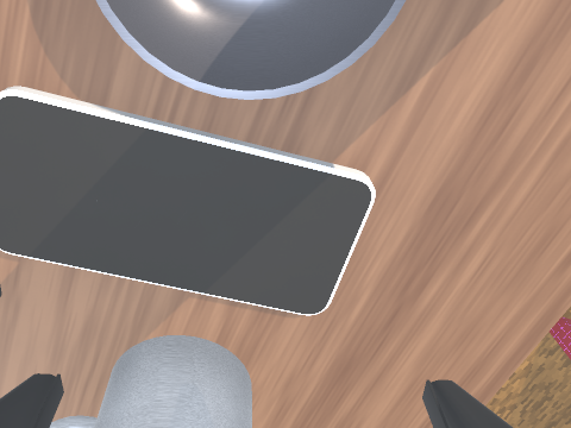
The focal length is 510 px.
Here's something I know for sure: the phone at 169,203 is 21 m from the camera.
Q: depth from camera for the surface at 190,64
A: 17 cm
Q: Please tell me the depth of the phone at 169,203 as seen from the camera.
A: It looks closer to 21 cm, so I'd double-check that 21 m.
